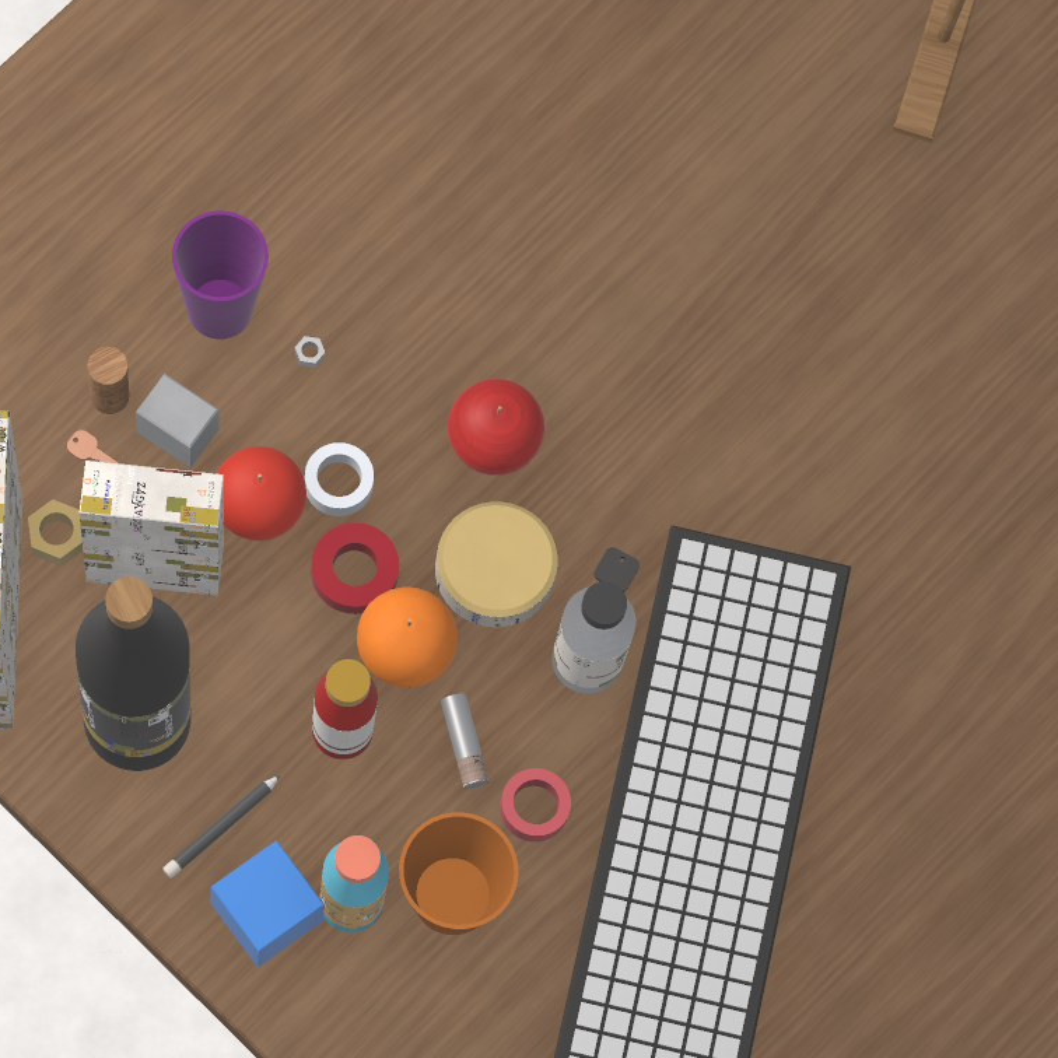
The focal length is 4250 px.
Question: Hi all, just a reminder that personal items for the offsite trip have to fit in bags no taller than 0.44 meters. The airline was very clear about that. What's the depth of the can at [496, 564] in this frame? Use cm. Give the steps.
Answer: True span ≈ 8.5 cm
Opposite edges: (435, 564), (556, 564)
Span in the image = 556 - 435 = 121 px
Depth = focal length × true span / span in the image = 4250 × 8.5 / 121 = 298.6 cm
